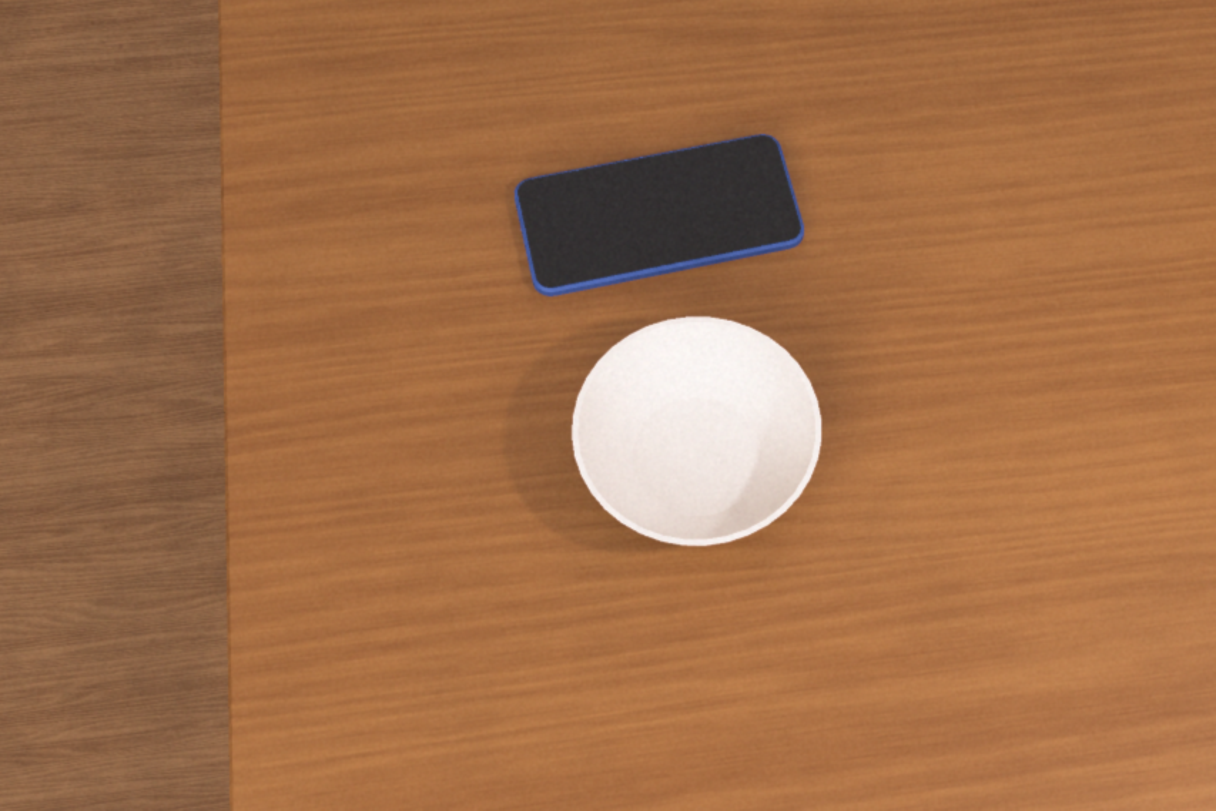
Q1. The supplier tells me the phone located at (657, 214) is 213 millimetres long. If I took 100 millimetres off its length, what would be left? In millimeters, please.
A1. 113 millimetres

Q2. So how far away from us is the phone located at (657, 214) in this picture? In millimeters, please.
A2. 1684 millimetres

